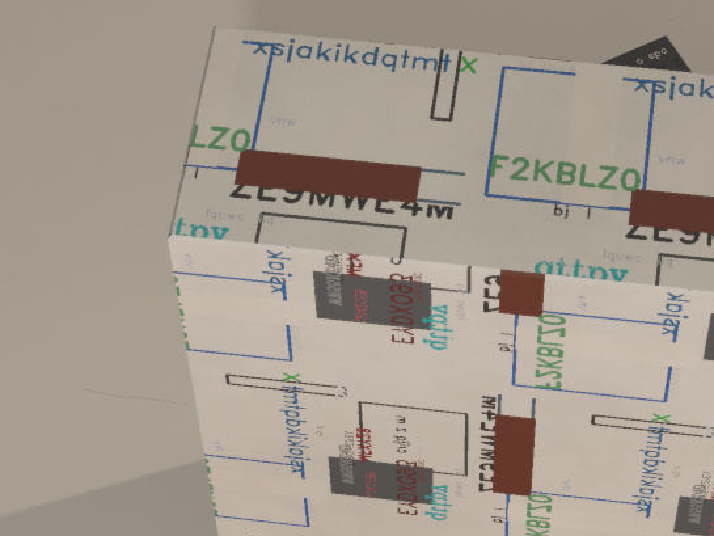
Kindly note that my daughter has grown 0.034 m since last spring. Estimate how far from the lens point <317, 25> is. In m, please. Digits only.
0.862
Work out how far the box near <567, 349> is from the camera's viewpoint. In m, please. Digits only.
0.585
